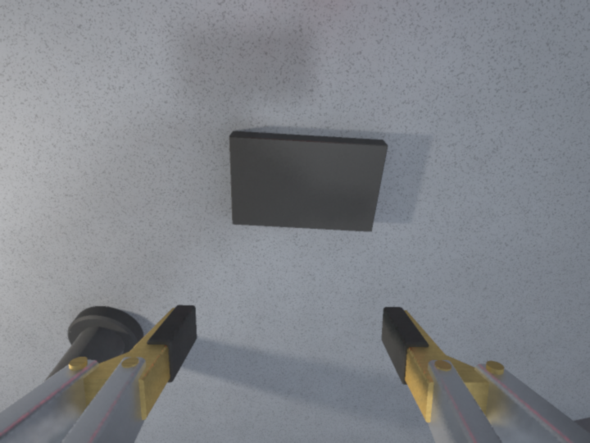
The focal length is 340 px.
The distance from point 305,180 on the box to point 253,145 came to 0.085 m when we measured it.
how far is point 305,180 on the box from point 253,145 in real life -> 0.085 m.
